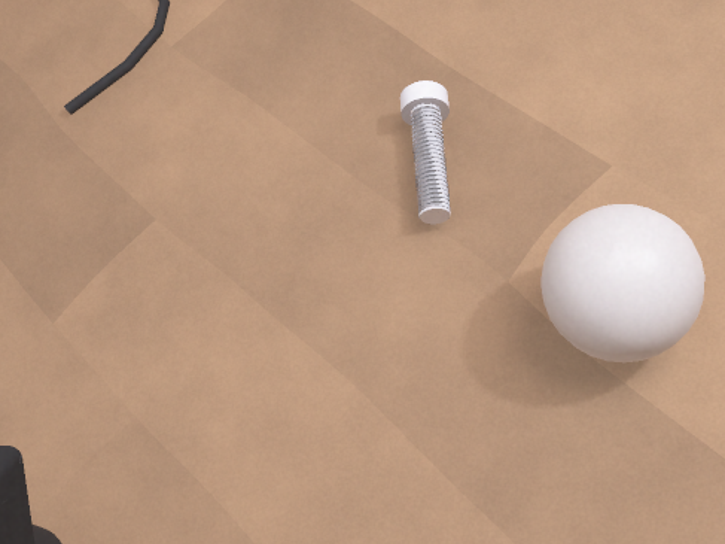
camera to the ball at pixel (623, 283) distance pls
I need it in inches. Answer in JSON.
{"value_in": 8.6}
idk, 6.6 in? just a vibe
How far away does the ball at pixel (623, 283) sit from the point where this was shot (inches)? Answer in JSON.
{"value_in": 8.6}
